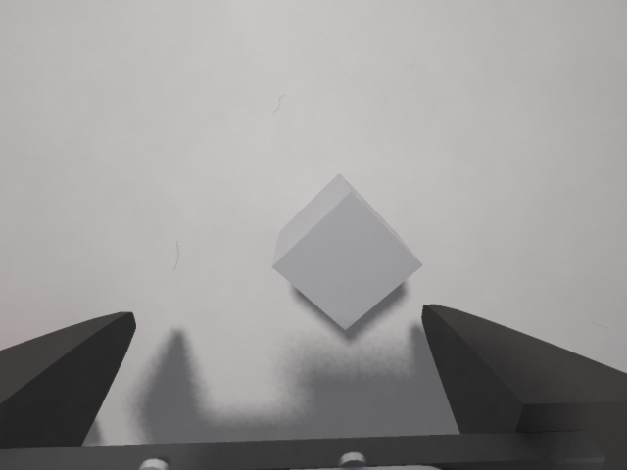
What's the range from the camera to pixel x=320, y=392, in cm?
around 16.2 centimeters
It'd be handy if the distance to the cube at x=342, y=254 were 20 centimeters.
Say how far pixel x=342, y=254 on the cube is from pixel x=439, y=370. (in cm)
around 4.5 centimeters
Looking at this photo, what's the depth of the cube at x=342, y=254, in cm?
around 10.1 centimeters
